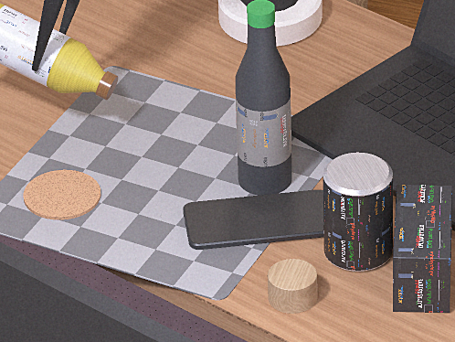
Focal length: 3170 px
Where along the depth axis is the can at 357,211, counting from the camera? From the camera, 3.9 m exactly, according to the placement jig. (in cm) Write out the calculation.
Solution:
Depth = 390.0 cm (your figure)
No estimate is needed, so the answer is 390.0 cm.
